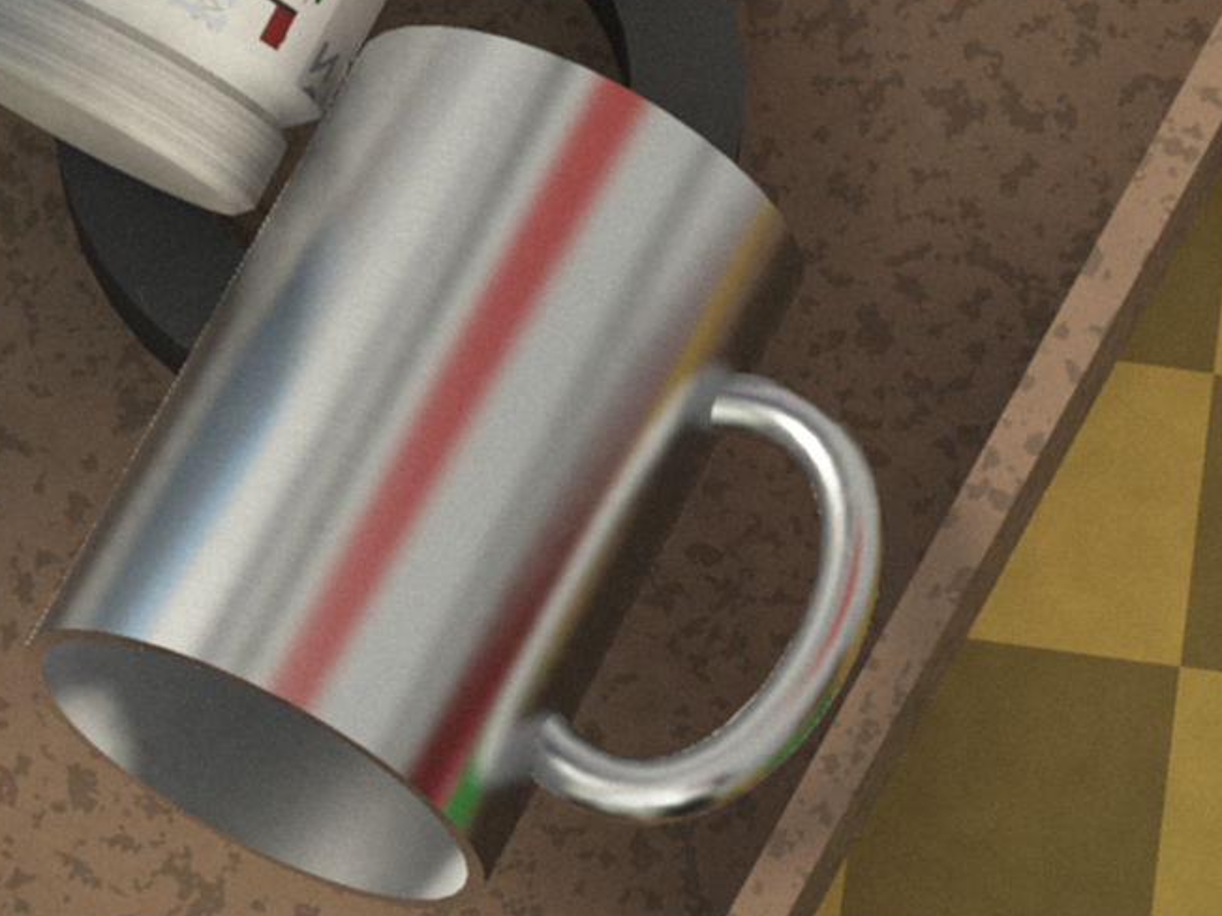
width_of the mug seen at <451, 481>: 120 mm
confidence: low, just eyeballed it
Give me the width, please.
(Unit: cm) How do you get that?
Distance from the camera ≈ 105.7 cm
Endpoints: (199, 336), (834, 694)
Size in the image = √((834 - 199)² + (694 - 336)²) = 729 px
Focal length ≈ 7010 px
True size = distance from the camera × size in the image / focal length = 105.7 × 729 / 7010 = 11.0 cm
